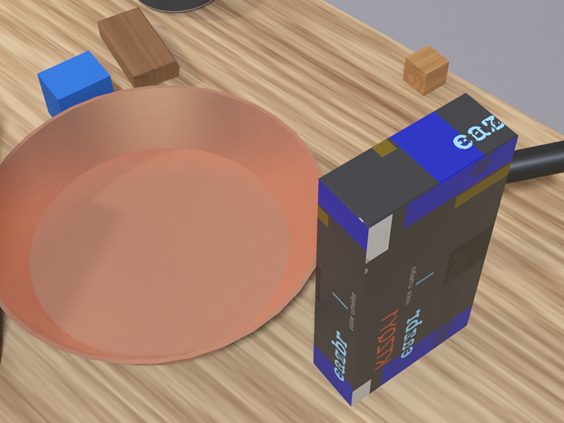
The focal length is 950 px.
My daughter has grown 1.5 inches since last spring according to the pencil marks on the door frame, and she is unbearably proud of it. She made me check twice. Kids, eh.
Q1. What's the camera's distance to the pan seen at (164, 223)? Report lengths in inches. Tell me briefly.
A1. Approximately 27.1 inches.

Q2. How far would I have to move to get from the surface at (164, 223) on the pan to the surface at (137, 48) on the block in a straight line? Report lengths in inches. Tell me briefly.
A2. About 6.9 inches apart.

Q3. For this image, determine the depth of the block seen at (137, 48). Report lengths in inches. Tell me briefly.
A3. Somewhere near 30.8 inches.

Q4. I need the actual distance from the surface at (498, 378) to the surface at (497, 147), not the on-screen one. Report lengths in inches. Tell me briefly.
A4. Approximately 7.6 inches.

